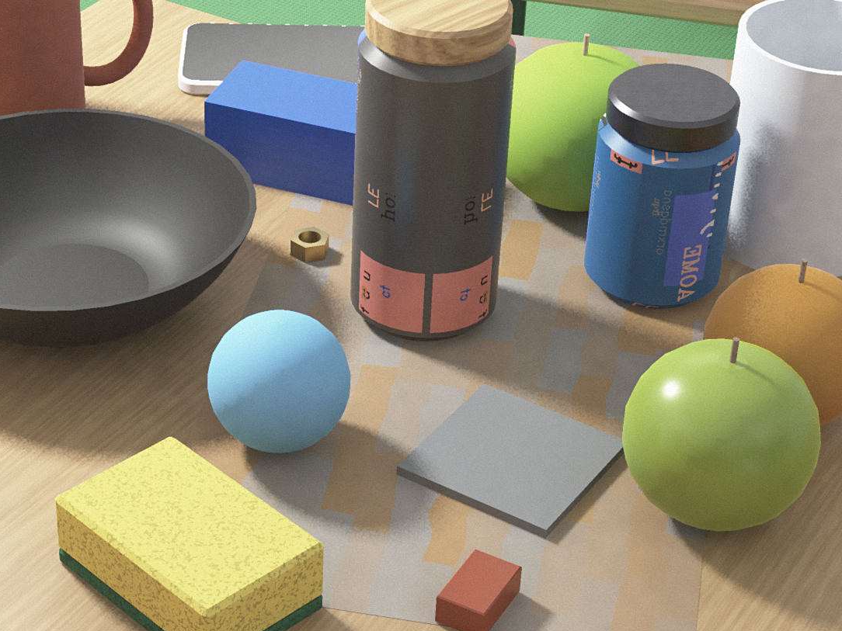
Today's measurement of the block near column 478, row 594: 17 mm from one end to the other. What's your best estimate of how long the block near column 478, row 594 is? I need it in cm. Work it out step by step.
True size ≈ 1.7 cm (your figure)
Answer: 1.7 cm
